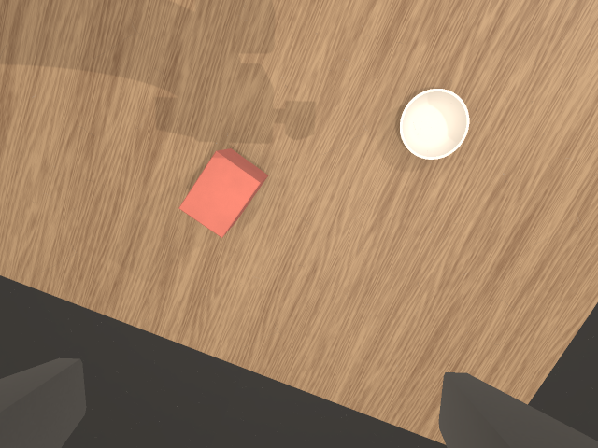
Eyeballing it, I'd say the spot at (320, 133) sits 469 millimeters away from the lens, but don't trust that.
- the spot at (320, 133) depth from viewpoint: 438 millimeters
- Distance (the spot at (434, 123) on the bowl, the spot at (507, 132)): 89 millimeters
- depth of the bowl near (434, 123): 426 millimeters
